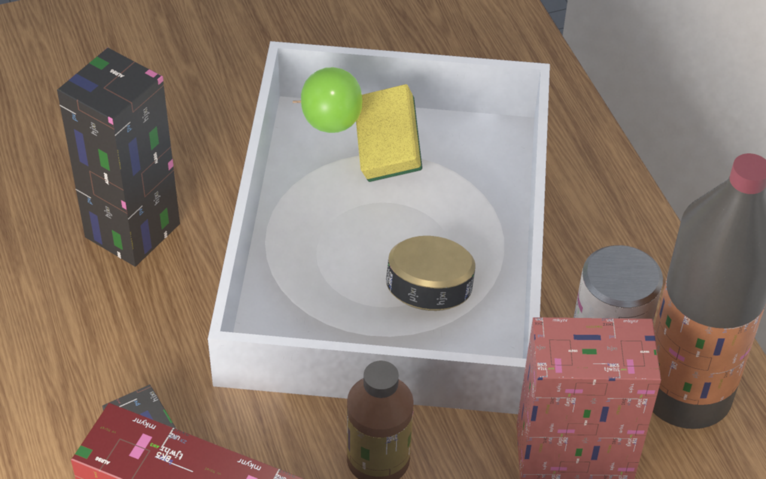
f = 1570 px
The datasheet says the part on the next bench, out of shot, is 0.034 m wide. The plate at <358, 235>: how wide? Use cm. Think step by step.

Depth ~ 157.0 cm
Endpoints: (265, 241), (504, 252)
Apparent size = sqrt((504 - 265)**2 + (252 - 241)**2) = 239 px
Actual size = depth * apparent size / focal length = 157.0 * 239 / 1570 = 23.9 cm
